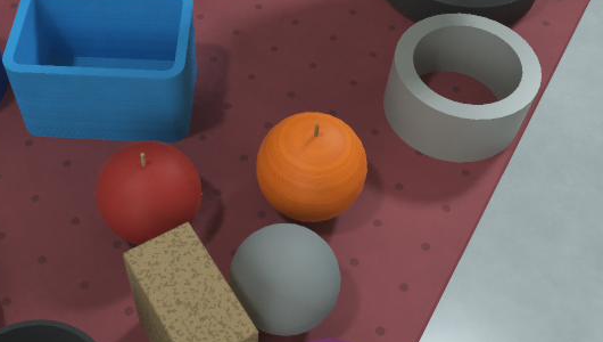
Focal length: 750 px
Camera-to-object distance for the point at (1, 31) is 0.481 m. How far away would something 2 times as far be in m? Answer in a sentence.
That comes to 0.962 m.
